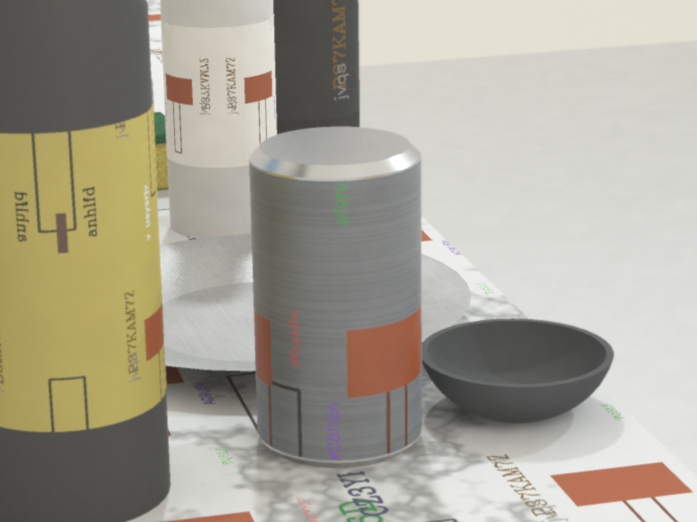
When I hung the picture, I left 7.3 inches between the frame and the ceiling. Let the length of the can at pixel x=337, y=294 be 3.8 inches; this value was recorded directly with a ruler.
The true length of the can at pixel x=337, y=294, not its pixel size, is 3.8 inches.
